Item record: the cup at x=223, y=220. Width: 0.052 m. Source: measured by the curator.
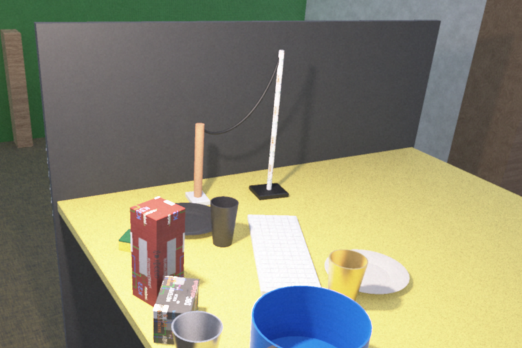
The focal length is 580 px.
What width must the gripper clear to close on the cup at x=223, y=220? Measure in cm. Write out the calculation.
Physical size = 5.2 cm (as stated)
There's nothing to calculate: the width is 5.2 cm.
